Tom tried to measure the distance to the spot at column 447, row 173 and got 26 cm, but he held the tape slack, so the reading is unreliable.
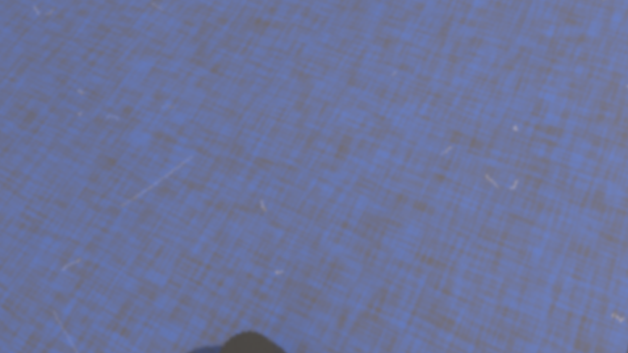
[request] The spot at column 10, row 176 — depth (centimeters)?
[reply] 26.3 cm.
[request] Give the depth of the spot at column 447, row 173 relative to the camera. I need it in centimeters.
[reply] 22.6 cm.
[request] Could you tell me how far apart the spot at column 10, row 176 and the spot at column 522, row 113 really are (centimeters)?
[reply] 22.3 cm.
